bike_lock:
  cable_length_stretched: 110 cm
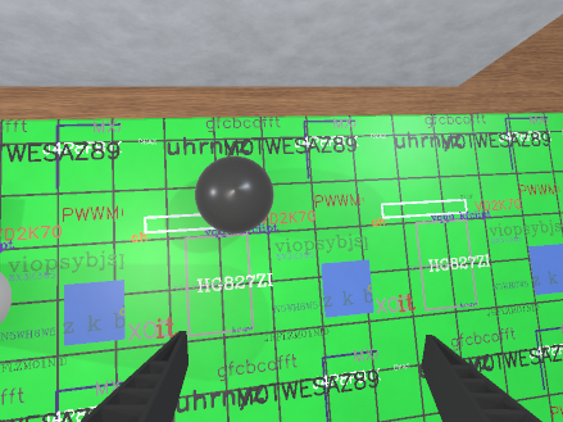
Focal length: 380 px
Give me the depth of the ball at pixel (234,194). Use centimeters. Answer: 29.5 cm
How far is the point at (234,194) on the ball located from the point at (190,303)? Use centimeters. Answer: 11.8 cm
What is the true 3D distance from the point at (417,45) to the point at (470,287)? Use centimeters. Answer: 78.3 cm
